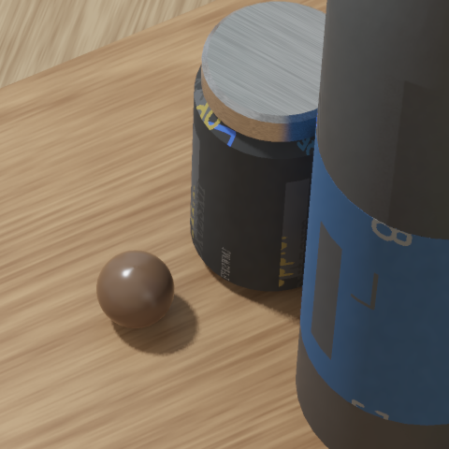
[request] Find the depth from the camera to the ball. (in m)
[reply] 1.158 meters
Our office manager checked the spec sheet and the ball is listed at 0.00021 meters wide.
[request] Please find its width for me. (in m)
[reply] It looks closer to 0.029 meters, so I'd double-check that 0.00021 meters.
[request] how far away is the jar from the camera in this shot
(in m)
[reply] 1.114 meters
